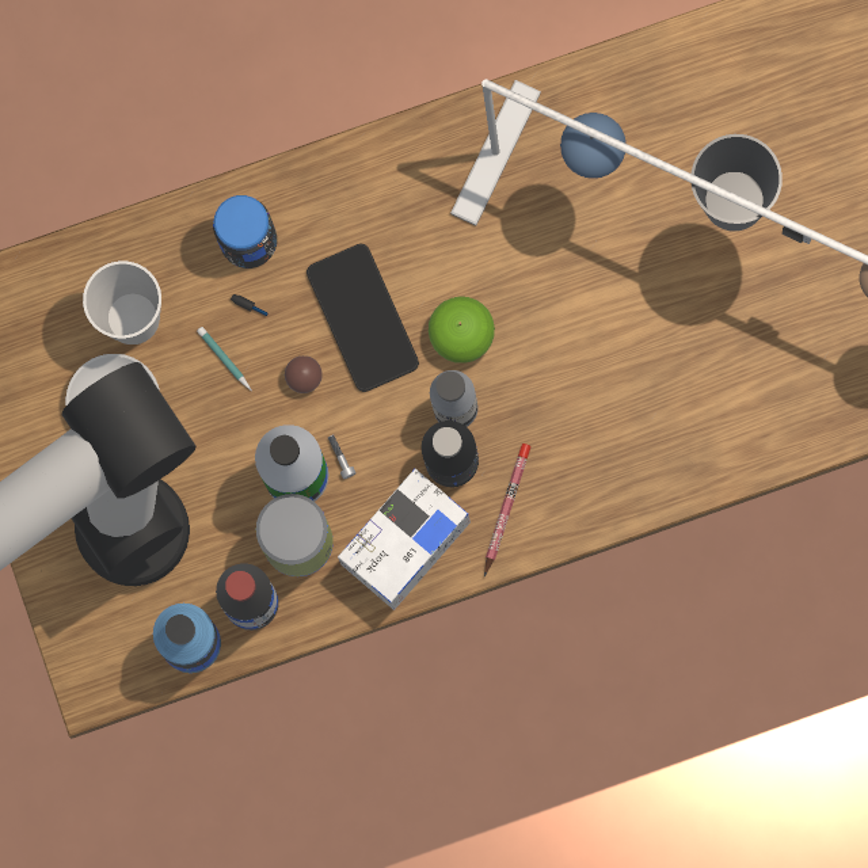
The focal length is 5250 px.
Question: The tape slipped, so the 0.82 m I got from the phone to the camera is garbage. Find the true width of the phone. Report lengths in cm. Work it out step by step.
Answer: Distance from the camera ≈ 556.7 cm
Endpoints: (332, 330), (393, 304)
Apparent size = √((393 - 332)² + (330 - 304)²) = 66 px
Physical size = distance from the camera · apparent size / focal length = 556.7 · 66 / 5250 = 7.0 cm
